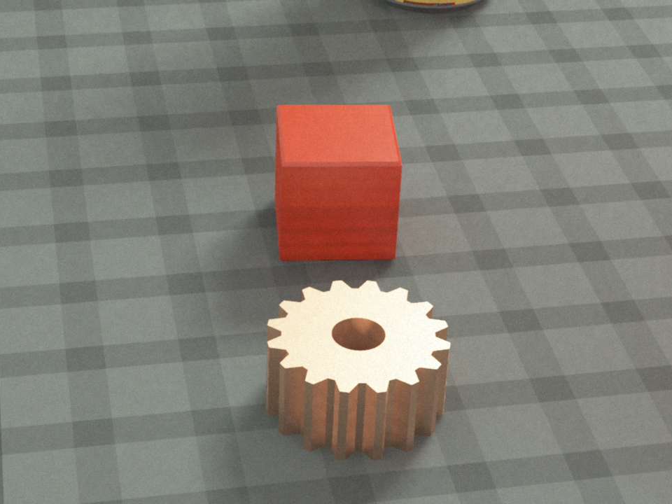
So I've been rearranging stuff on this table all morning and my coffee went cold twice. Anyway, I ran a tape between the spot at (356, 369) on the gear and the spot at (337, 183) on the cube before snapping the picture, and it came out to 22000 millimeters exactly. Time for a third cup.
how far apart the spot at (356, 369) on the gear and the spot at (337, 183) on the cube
That 22000 millimeters doesn't fit this picture. I'd estimate 74 millimeters.
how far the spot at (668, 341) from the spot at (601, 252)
Roughly 43 millimeters in a straight line.
